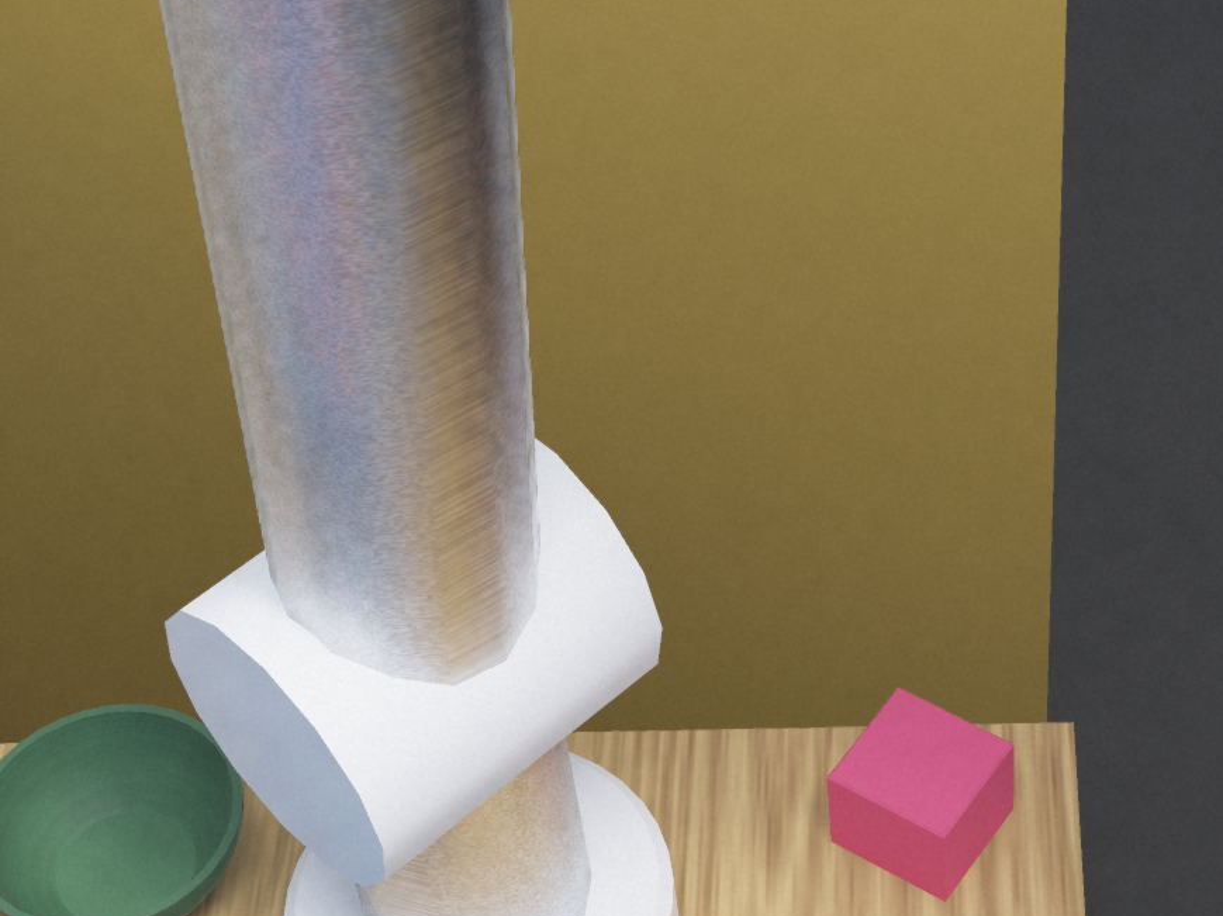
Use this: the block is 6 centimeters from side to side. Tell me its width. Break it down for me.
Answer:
Real span = 6.0 cm, as given
No estimate is needed, so the answer is 6.0 cm.
